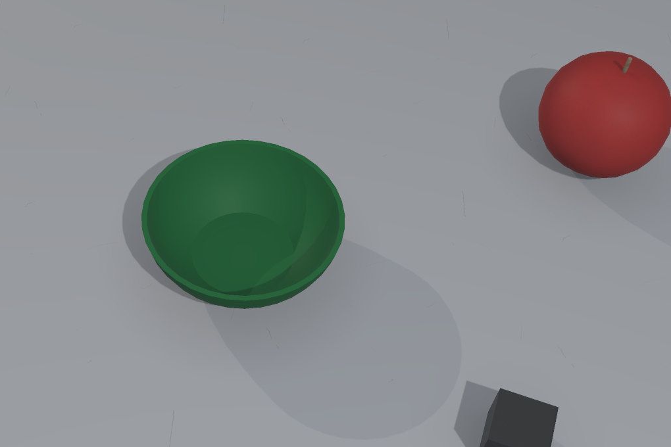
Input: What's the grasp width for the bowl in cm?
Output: 11 cm
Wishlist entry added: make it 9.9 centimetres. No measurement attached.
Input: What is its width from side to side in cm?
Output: 11 cm
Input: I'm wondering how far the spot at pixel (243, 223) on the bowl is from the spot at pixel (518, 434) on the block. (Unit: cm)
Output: 20 cm
